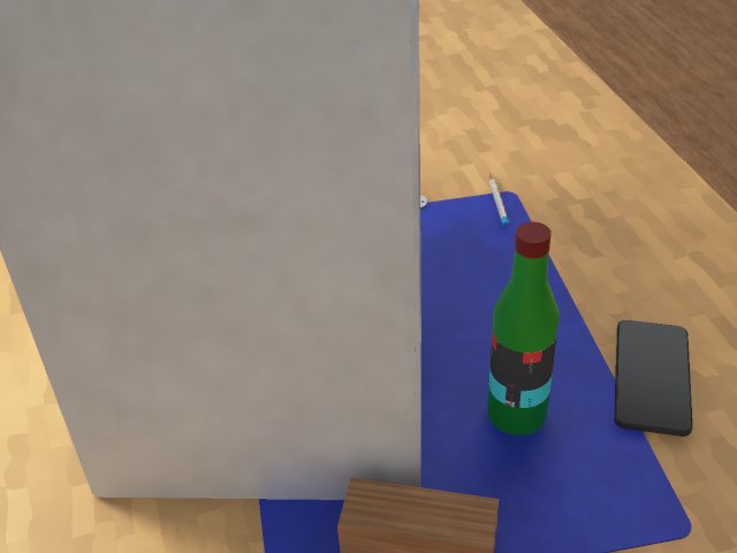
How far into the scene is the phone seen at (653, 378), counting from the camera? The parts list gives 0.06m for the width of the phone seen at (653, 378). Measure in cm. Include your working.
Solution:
True span = 6.0 cm (from the question)
Edges: (615, 377), (690, 379)
Span in pixels = sqrt((690 - 615)**2 + (379 - 377)**2) = 75 px
Focal length ~ 940 px
Depth = focal length * true span / span in pixels = 940 * 6.0 / 75 = 75.2 cm
